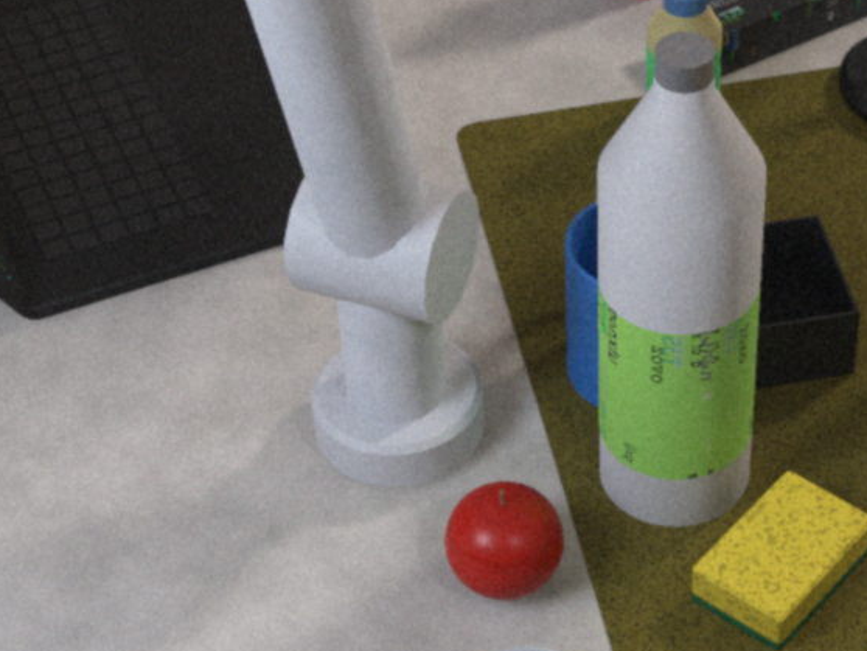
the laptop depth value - 159 cm
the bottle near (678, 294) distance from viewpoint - 123 cm
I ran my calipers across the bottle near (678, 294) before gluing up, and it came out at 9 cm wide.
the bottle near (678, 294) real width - 9 cm
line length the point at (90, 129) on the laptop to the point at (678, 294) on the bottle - 58 cm
